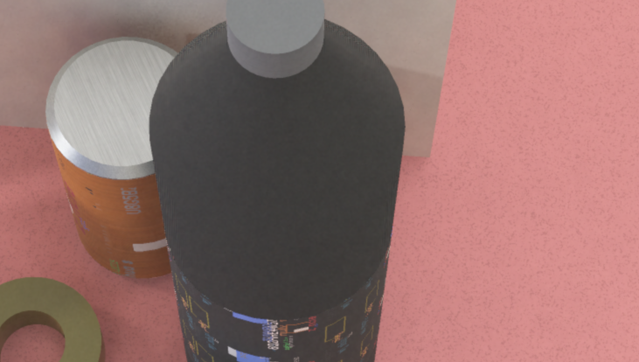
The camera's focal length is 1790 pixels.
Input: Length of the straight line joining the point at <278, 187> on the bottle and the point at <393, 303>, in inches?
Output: 10.4
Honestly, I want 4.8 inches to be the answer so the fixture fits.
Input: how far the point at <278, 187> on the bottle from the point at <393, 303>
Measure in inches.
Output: 10.4
